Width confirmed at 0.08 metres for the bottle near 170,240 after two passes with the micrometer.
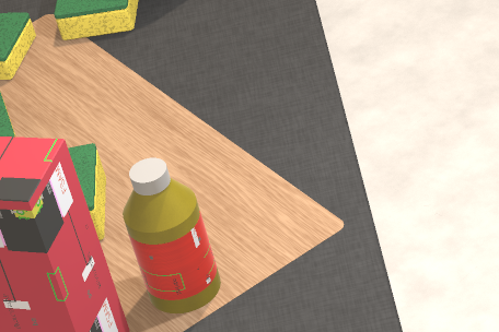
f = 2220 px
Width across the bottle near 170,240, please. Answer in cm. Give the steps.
Physical size = 8.0 cm (from the question)
No estimate is needed, so the answer is 8.0 cm.
